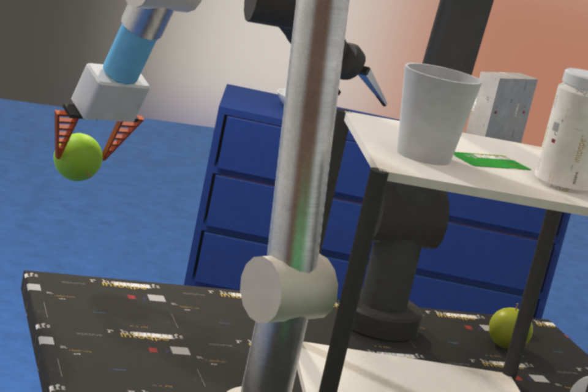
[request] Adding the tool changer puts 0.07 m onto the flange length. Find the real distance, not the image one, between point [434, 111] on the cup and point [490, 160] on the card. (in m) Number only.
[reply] 0.14
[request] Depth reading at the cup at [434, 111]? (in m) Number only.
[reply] 1.4
